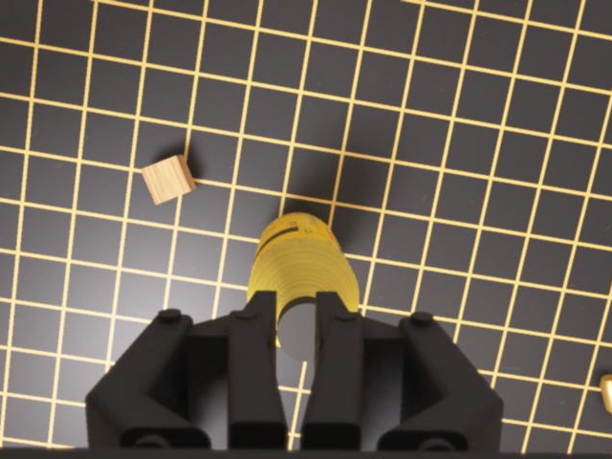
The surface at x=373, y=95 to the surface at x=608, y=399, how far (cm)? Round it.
34 cm

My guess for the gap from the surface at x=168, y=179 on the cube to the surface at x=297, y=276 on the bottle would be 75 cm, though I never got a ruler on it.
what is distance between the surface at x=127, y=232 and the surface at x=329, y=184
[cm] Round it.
17 cm

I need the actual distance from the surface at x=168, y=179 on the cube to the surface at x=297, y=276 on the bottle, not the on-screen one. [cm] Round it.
17 cm

